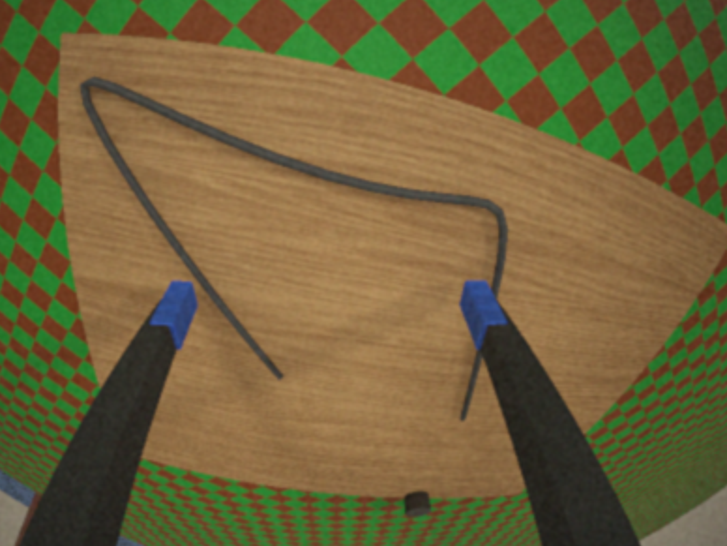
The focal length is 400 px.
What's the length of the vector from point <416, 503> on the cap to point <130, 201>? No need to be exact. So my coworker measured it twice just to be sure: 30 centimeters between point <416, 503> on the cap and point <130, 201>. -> 30 centimeters
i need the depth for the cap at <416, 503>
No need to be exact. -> around 29 centimeters
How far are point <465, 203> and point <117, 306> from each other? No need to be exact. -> around 17 centimeters
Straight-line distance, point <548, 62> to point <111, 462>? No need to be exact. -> around 19 centimeters
